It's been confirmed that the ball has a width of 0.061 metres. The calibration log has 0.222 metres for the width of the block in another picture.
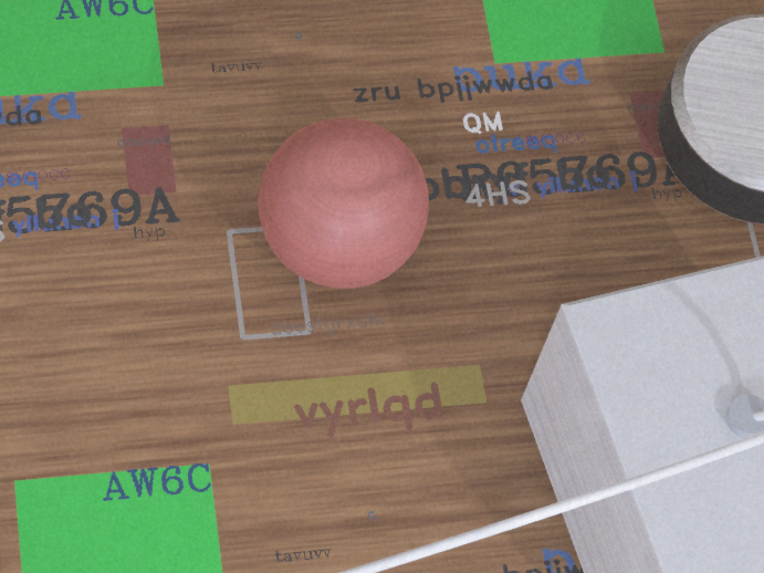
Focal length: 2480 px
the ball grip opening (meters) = 0.061
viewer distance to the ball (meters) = 0.875
